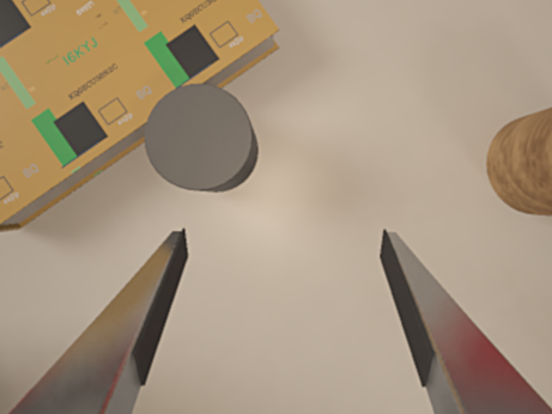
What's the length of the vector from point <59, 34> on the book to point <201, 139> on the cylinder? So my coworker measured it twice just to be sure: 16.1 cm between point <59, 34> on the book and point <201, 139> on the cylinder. 16.1 cm
